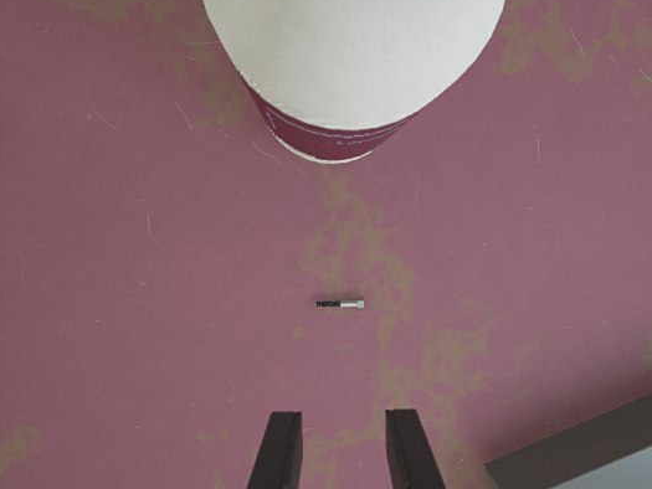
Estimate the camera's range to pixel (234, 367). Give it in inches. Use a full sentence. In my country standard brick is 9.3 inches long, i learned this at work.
Relative to the camera, pixel (234, 367) sits at a depth of 8.6 inches.
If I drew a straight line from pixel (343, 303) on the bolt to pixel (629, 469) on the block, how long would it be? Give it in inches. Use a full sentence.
In the real scene, pixel (343, 303) on the bolt and pixel (629, 469) on the block are separated by 5 inches, point to point.
